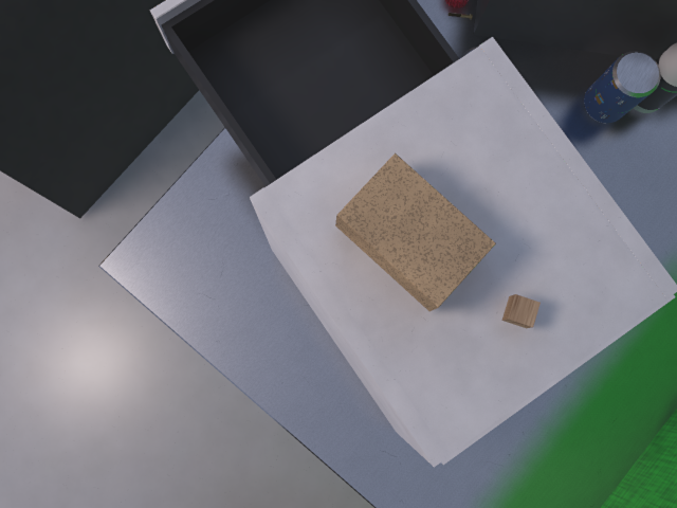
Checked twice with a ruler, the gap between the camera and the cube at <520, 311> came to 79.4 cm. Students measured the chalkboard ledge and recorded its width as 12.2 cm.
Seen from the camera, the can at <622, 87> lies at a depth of 113.7 cm.
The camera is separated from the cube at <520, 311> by 79.4 cm.
